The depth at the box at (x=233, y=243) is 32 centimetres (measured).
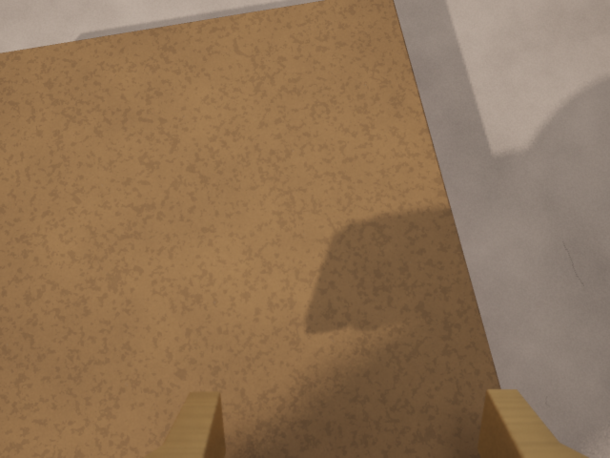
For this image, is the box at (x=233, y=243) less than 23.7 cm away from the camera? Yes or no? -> No
